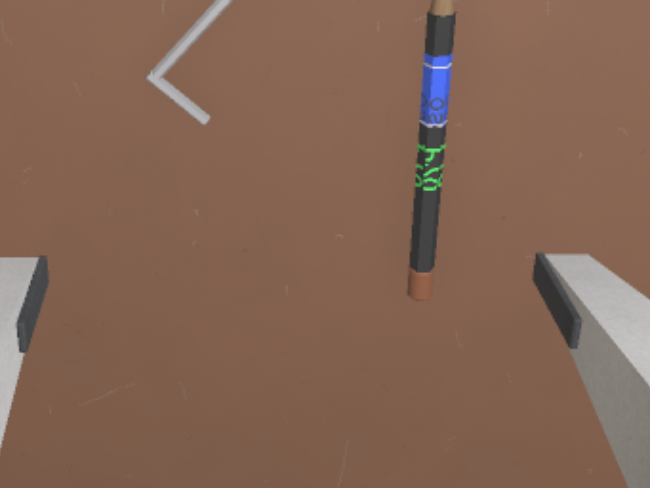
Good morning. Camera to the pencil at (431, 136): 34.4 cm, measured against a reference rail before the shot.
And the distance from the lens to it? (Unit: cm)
I'll go with the given 34.4 cm.

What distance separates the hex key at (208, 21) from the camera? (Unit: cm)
The camera is 32.3 cm from the hex key at (208, 21).

